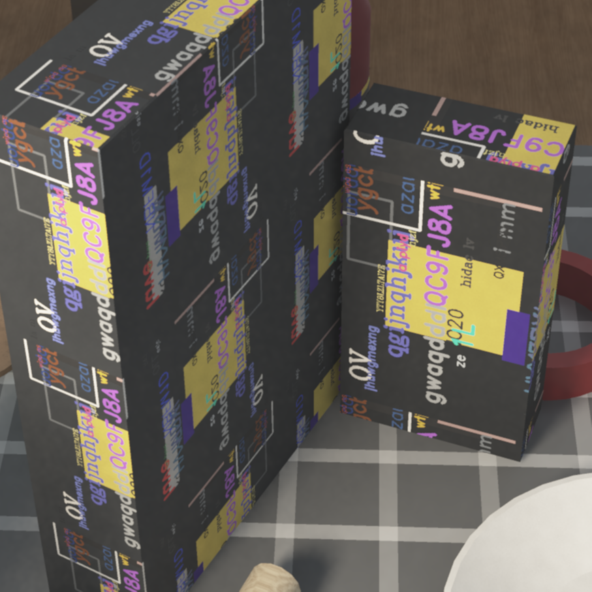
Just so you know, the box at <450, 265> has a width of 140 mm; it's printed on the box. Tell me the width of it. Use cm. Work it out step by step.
Physical size = 14.0 cm (given)
Answer: 14.0 cm
